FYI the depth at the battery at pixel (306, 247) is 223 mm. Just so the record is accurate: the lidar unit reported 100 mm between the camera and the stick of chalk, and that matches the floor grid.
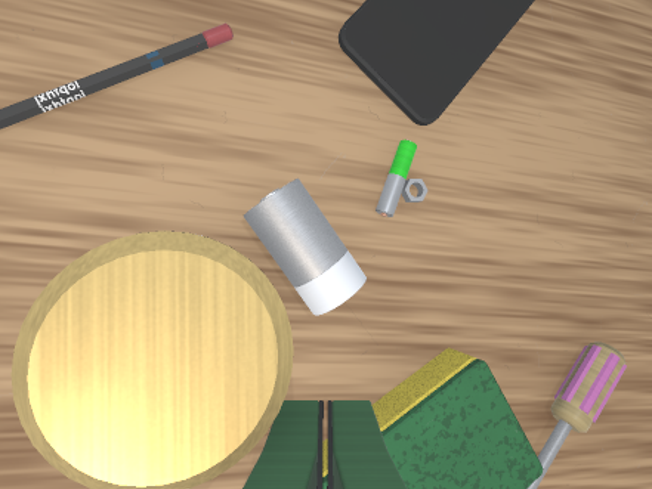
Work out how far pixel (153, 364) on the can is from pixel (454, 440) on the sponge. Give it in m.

About 0.203 metres

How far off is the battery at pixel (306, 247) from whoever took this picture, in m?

0.223 metres

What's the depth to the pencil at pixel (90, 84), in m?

About 0.224 metres

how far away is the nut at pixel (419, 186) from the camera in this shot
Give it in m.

About 0.279 metres

